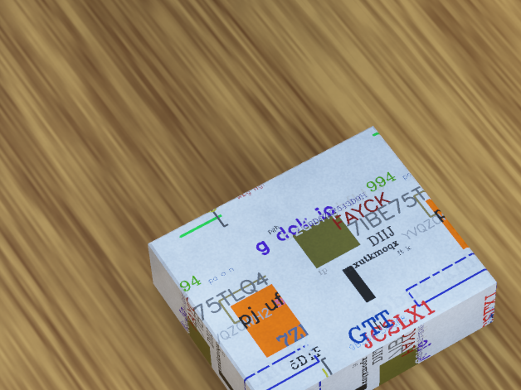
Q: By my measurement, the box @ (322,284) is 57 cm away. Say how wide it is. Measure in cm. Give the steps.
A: Distance from the camera = 57.0 cm (as stated)
Edges: (200, 350), (442, 213)
Size in pixels = √((442 - 200)² + (350 - 213)²) = 278 px
Focal length ≈ 2350 px
Physical size = distance from the camera · size in pixels / focal length = 57.0 · 278 / 2350 = 6.7 cm
